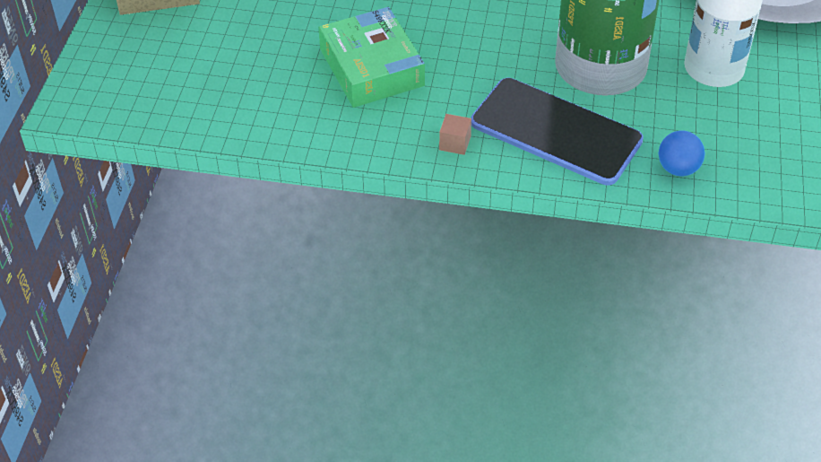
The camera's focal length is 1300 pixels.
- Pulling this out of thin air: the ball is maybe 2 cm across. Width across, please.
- 4 cm or so.
